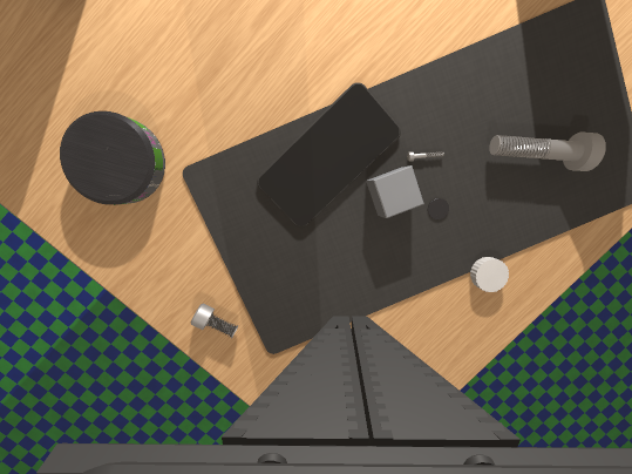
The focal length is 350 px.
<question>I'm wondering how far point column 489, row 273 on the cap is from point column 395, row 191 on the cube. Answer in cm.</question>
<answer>14.7 cm.</answer>
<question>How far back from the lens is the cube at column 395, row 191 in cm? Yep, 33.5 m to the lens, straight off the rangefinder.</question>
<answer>I think there's been a mix-up: it looks like 33.5 cm, not 33.5 m.</answer>
